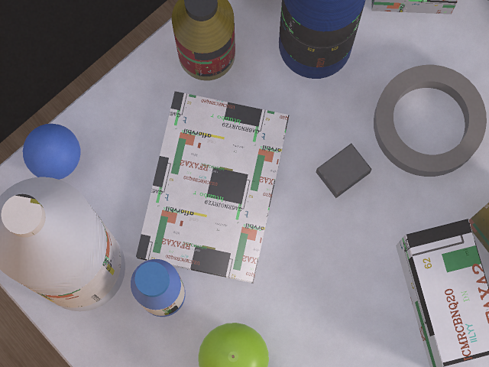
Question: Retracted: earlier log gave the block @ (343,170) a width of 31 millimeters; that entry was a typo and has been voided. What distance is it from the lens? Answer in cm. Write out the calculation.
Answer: Actual span ≈ 4.5 cm
Edges: (325, 184), (361, 157)
Span in the image = sqrt((361 - 325)^2 + (184 - 157)^2) = 45 px
Focal length ≈ 1160 px
Depth = focal length * actual span / span in the image = 1160 * 4.5 / 45 = 116.0 cm
